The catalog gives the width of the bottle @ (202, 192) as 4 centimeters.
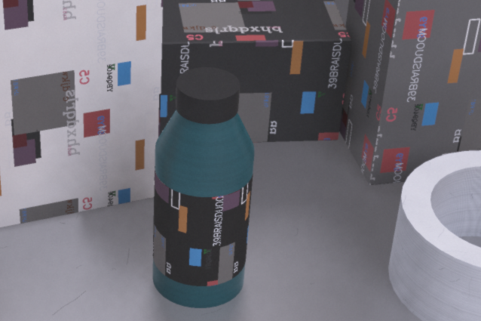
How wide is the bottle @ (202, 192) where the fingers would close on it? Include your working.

Actual size = 4.0 cm (as stated)
No estimate is needed, so the answer is 4.0 cm.
